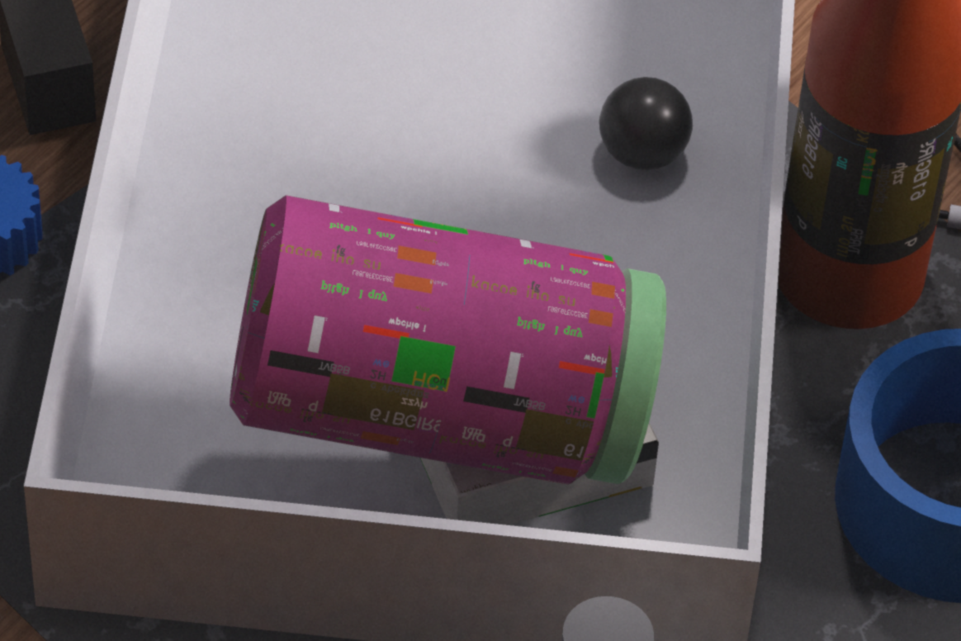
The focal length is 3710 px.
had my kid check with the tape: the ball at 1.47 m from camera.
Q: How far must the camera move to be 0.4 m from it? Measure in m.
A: 1.07 m
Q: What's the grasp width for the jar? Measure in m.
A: 0.08 m
